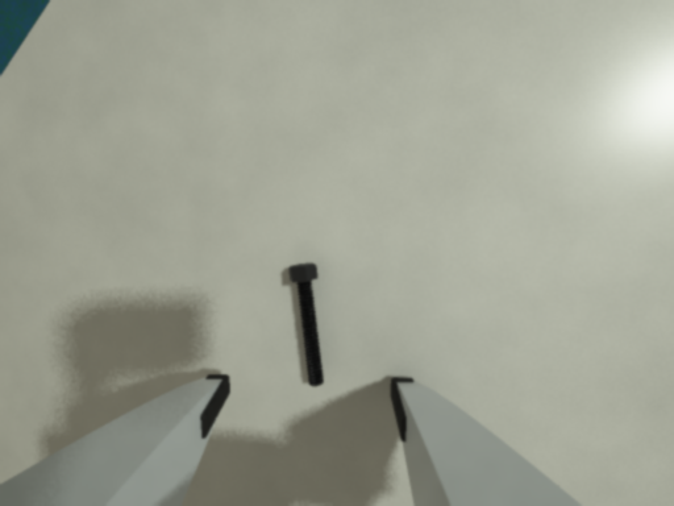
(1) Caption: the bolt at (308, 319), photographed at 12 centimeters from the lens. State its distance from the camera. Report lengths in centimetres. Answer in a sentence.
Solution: Relative to the camera, the bolt at (308, 319) sits at a depth of 12 centimeters.
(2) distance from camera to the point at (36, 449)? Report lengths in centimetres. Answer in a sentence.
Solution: The z-distance from the camera to the point at (36, 449) is 16.7 centimeters.
